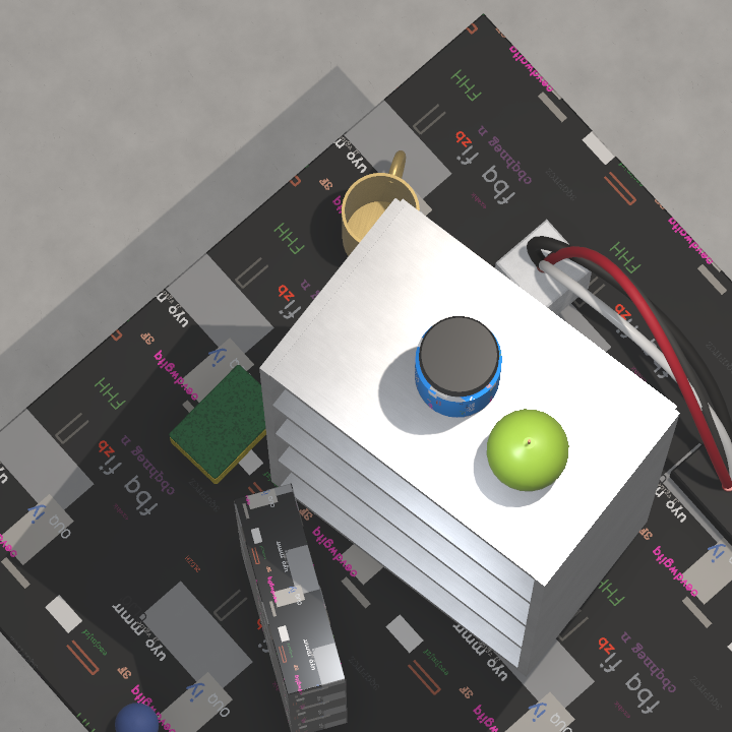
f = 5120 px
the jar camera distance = 4.43 m
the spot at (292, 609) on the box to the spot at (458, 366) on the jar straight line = 0.41 m
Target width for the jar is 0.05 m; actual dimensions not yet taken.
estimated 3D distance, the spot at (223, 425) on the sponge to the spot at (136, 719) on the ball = 0.3 m
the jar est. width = 0.07 m
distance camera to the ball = 4.98 m
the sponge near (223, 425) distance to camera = 5.04 m
